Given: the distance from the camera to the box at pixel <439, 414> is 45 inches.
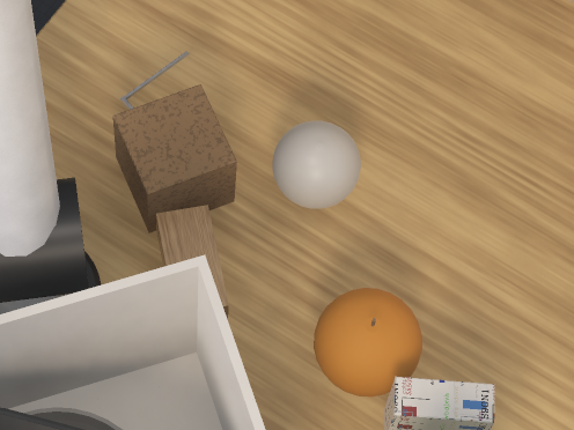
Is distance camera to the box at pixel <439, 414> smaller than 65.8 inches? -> Yep
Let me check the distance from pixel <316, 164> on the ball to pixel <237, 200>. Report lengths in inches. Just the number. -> 3.2
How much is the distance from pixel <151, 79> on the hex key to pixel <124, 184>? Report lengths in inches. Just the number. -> 3.4
